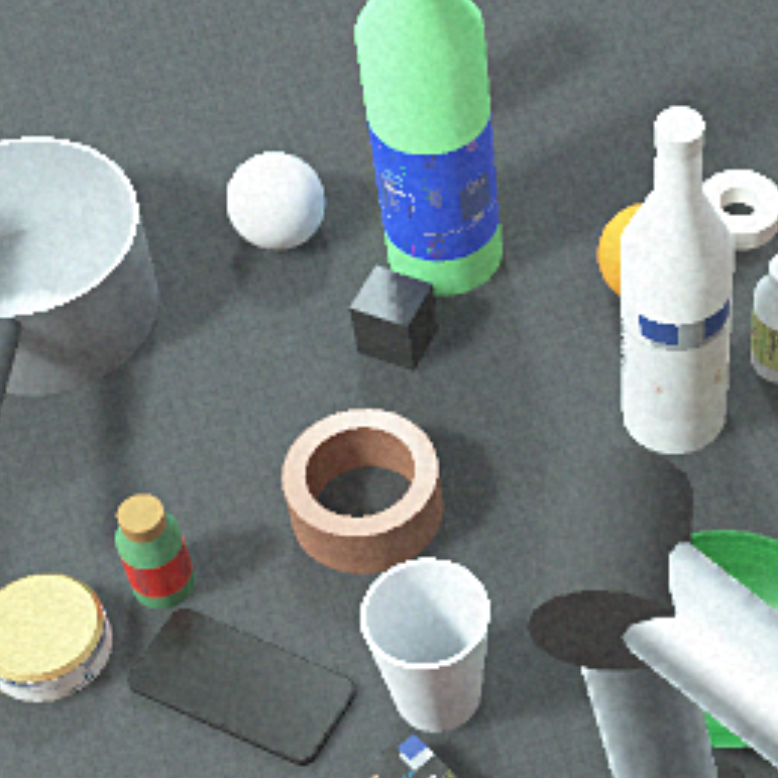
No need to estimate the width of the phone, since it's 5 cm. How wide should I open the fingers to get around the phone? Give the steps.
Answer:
Actual span = 5.0 cm (given)
So the width is 5.0 cm.
